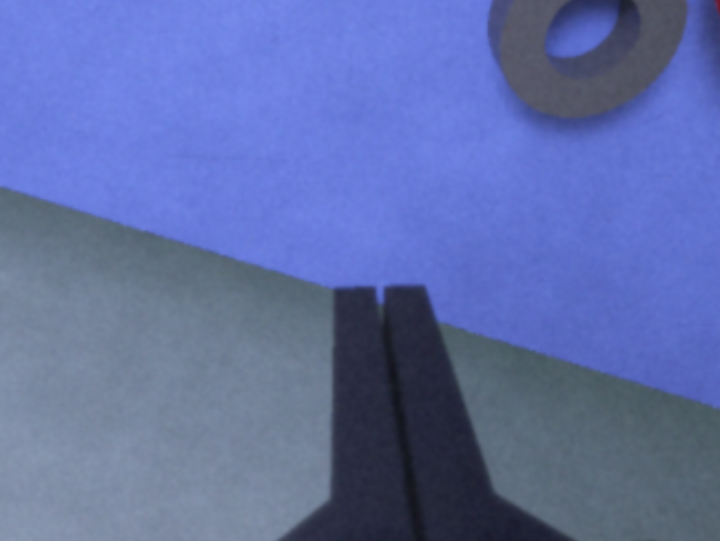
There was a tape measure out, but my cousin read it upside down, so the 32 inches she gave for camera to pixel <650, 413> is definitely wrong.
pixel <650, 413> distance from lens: 43 inches
